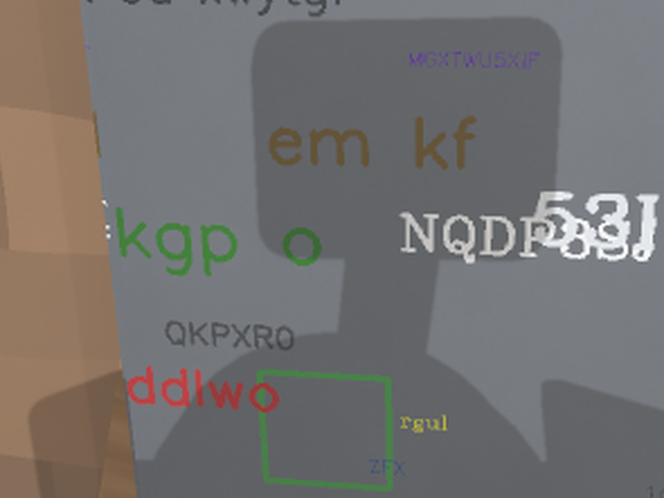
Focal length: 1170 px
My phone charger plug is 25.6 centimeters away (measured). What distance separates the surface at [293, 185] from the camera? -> Looks like 20 centimeters.
